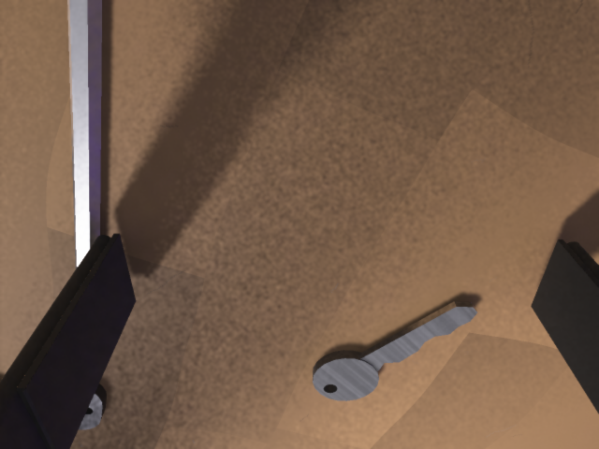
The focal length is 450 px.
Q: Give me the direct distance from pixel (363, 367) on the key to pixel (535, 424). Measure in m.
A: 0.066 meters
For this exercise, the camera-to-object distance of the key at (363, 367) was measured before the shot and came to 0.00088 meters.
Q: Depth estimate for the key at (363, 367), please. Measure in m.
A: It looks closer to 0.124 meters, so I'd double-check that 0.00088 meters.
